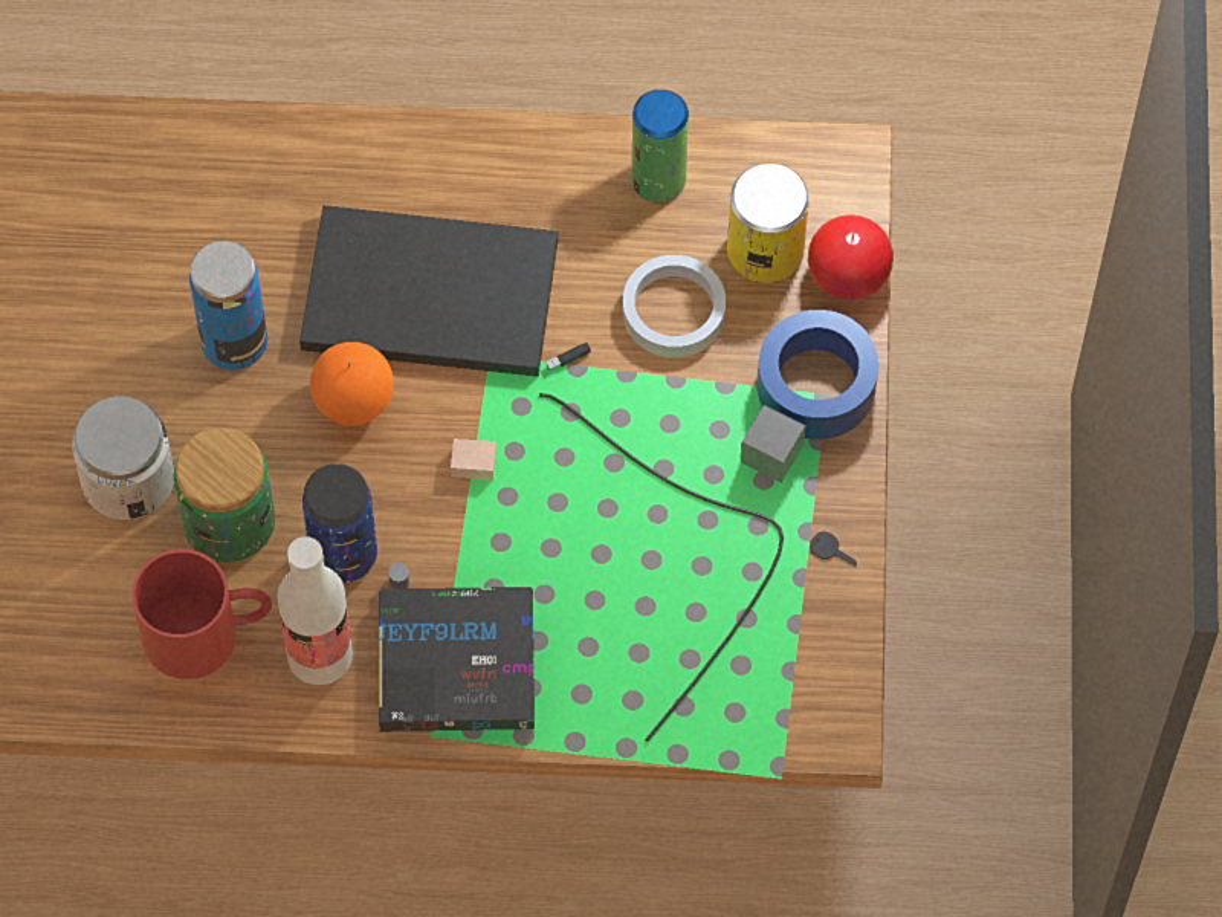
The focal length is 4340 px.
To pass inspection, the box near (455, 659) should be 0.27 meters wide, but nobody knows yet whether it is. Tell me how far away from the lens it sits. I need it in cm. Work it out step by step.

Actual size: about 14.1 cm
Edge pixels: (379, 659), (533, 659)
Apparent size = 533 - 379 = 154 px
Distance = focal length * actual size / apparent size = 4340 * 14.1 / 154 = 397.4 cm
